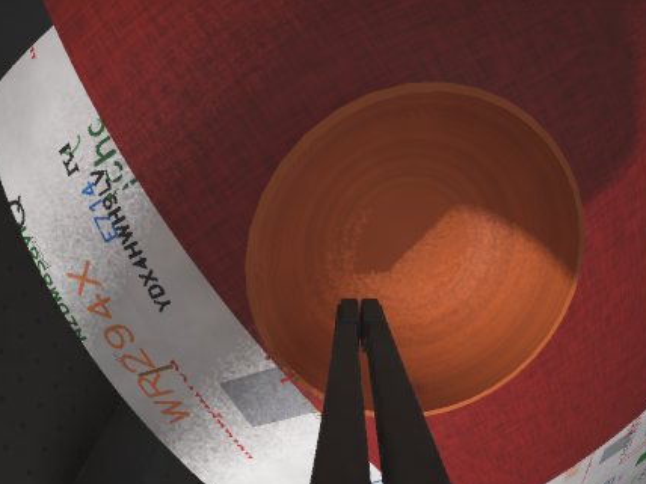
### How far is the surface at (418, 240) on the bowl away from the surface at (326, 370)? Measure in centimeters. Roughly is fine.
7

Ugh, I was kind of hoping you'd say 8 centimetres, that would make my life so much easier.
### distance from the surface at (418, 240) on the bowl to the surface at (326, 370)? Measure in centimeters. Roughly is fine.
7

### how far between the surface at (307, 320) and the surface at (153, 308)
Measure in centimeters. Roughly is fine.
9

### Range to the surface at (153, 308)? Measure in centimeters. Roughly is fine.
16

